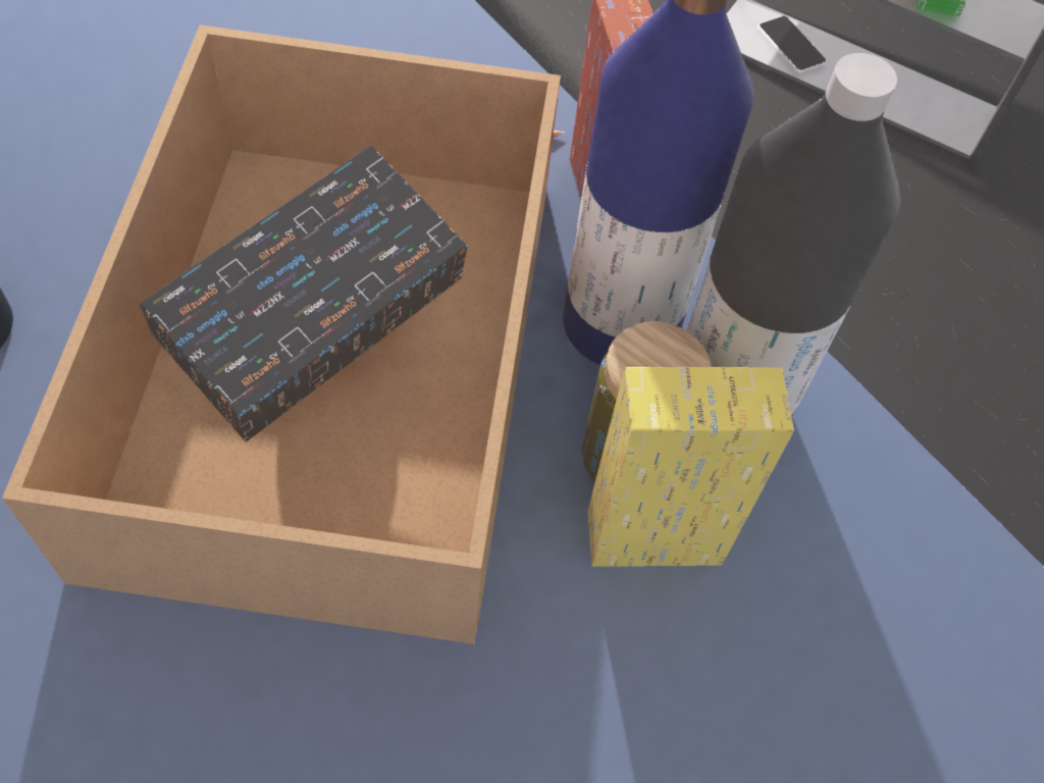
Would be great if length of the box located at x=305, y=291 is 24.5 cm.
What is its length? about 18.1 cm
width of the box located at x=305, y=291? about 10.1 cm
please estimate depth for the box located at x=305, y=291 about 68.7 cm
